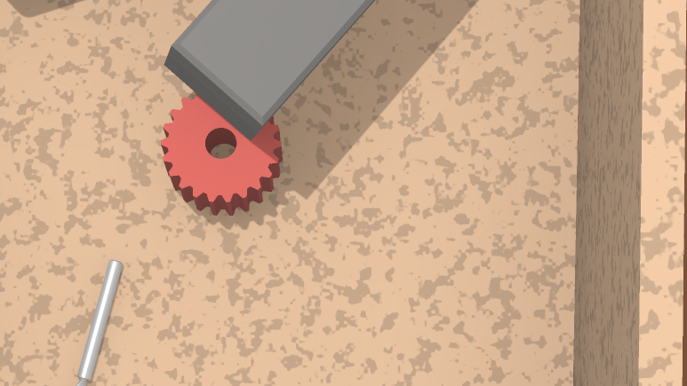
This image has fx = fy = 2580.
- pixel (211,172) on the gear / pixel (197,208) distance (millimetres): 18
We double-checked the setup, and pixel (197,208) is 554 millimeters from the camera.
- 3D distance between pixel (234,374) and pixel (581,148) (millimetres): 88
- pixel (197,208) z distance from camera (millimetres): 554
